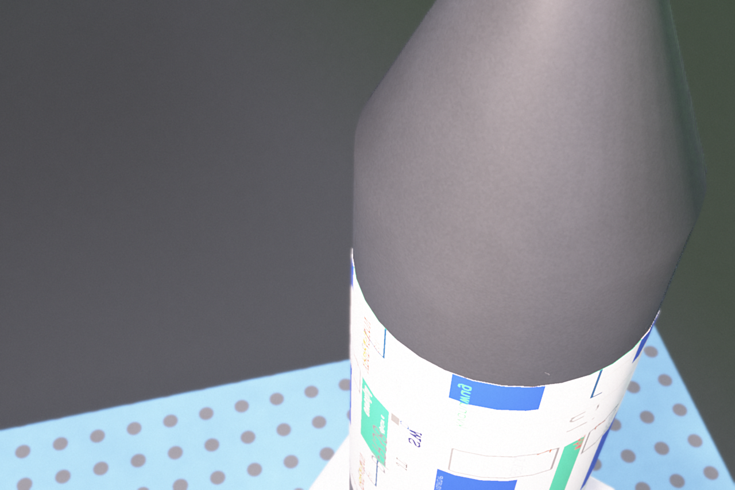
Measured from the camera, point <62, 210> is 169.7 centimetres away.
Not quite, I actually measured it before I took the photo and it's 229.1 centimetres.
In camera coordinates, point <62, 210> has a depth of 229.1 centimetres.
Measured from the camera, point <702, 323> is 213.9 centimetres away.
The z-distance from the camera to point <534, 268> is 27.1 centimetres.
